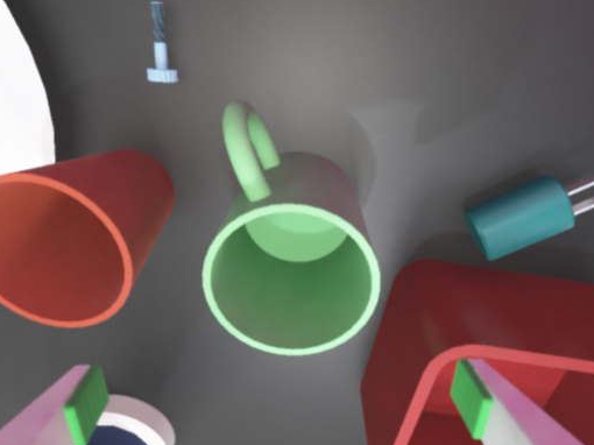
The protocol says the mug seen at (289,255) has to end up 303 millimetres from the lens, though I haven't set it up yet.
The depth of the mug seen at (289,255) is 243 millimetres.
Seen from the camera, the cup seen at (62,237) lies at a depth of 201 millimetres.
